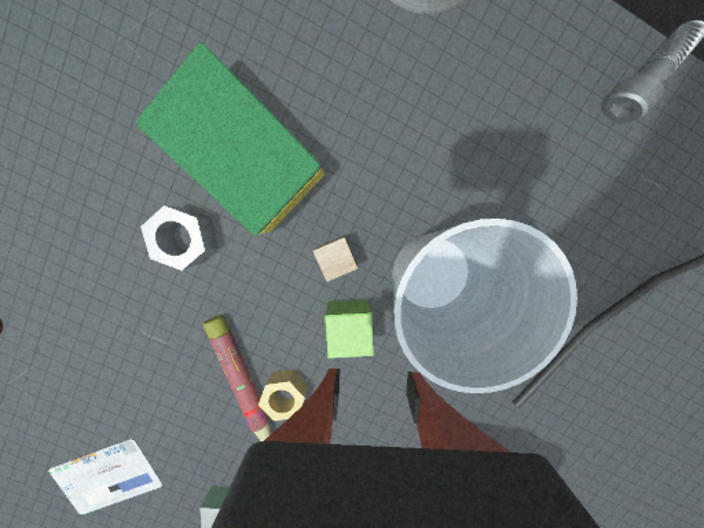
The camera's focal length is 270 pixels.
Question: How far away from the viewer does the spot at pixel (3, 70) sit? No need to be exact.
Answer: 18 centimeters

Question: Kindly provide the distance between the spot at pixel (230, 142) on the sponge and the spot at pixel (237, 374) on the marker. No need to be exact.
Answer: 17 centimeters

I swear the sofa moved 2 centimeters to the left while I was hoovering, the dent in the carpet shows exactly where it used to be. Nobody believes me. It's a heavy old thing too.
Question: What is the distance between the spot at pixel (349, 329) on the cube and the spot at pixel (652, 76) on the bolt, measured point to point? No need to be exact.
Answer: 25 centimeters

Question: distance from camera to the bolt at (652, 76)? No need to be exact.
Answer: 17 centimeters

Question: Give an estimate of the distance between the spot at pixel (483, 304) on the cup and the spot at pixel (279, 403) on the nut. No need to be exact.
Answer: 18 centimeters

